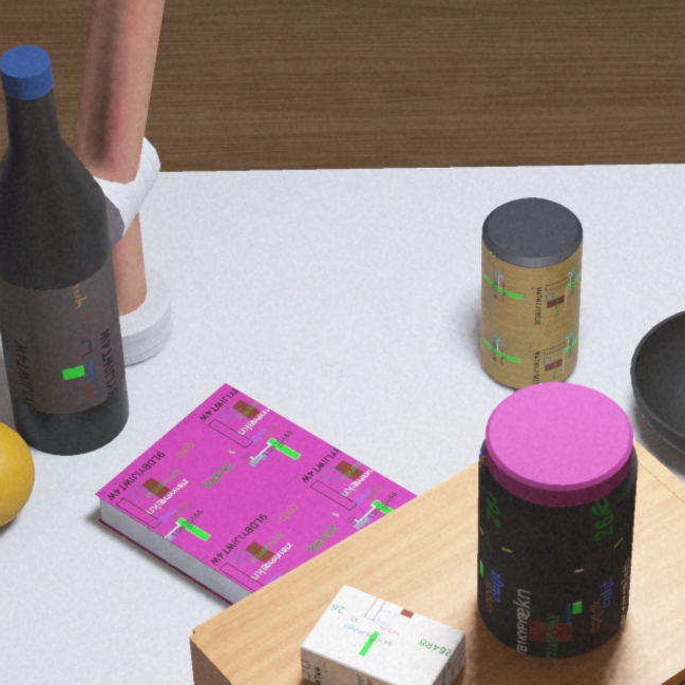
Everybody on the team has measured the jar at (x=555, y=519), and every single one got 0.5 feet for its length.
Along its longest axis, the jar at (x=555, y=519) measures 0.5 feet.
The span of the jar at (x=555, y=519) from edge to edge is 0.3 feet.
